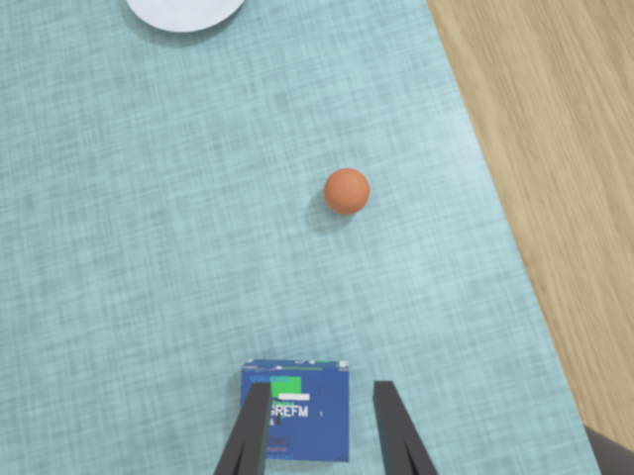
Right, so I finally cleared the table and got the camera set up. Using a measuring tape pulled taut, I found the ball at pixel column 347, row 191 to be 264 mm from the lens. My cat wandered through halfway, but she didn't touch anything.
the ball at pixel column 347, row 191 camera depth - 264 mm
